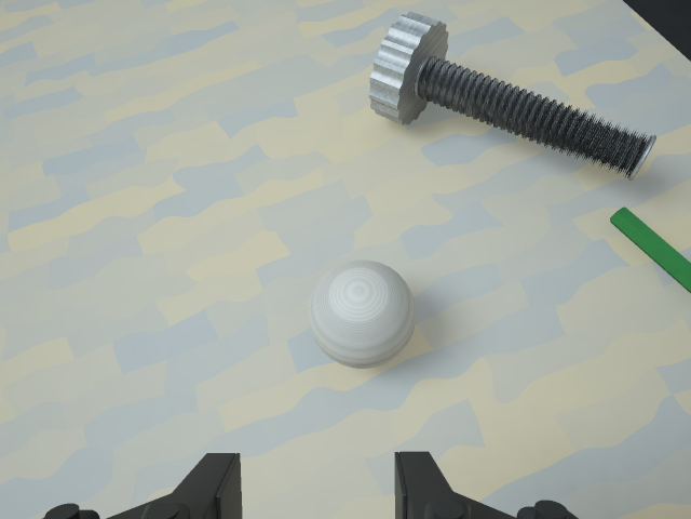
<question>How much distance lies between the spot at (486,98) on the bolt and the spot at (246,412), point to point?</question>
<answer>16.3 cm</answer>
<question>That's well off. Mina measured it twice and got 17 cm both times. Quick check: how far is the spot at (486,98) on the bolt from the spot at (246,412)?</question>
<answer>17 cm</answer>
